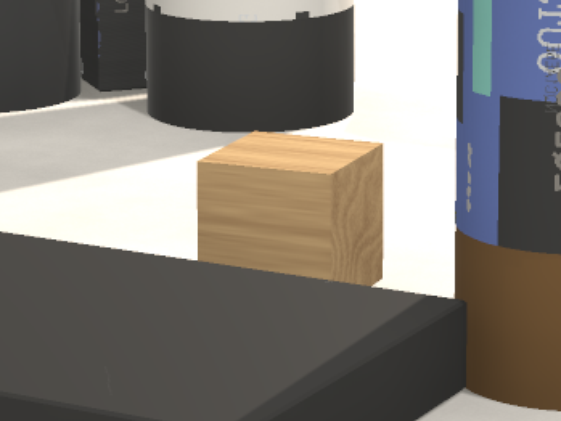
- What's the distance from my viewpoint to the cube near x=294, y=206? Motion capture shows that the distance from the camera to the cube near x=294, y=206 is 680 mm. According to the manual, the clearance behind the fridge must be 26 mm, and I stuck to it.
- 680 mm
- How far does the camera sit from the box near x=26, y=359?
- approximately 579 mm
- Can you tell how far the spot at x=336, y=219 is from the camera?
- approximately 681 mm
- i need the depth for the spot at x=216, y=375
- approximately 568 mm
